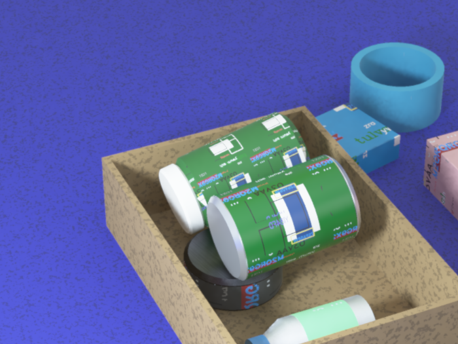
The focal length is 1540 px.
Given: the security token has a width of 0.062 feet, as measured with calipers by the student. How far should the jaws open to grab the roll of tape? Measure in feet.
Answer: About 0.3 feet across.
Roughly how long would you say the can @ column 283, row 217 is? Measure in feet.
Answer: Around 0.4 feet long.
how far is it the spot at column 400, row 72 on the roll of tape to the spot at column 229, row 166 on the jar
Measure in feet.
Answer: Approximately 1.1 feet.
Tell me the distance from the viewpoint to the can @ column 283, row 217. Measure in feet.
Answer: 4.1 feet from the camera.
